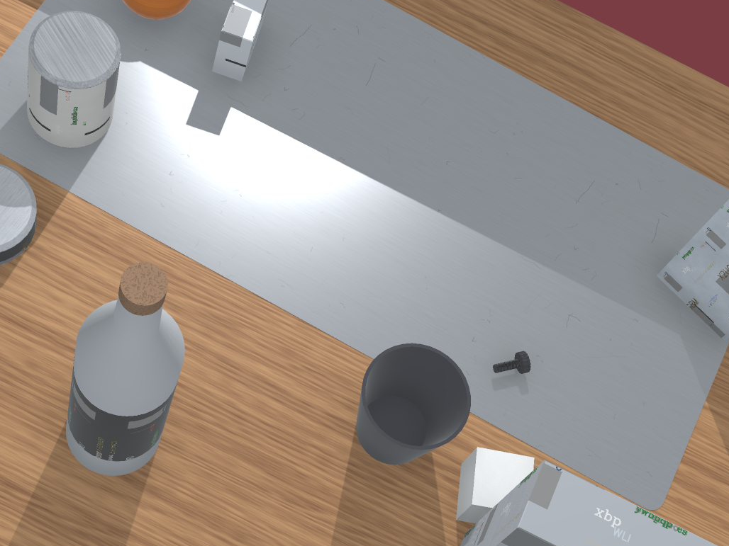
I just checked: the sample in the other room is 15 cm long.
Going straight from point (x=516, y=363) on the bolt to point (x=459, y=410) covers 11.1 cm.
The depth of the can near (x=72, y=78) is 124 cm.
